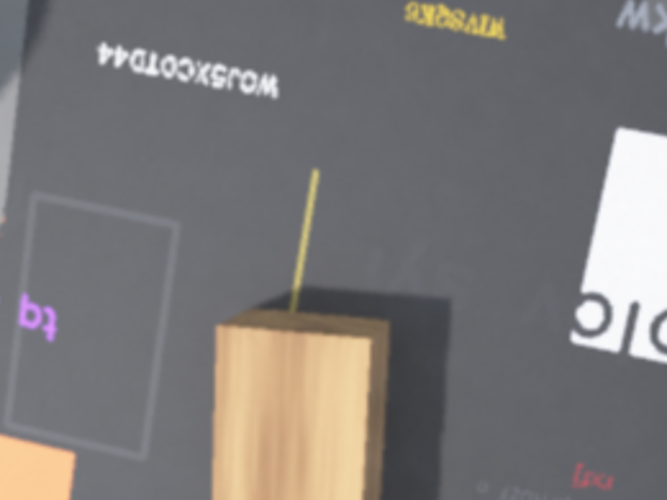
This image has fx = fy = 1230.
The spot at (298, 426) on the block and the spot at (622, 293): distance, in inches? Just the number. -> 2.7
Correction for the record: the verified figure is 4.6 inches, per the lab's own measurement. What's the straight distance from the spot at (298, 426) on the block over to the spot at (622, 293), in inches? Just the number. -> 4.6
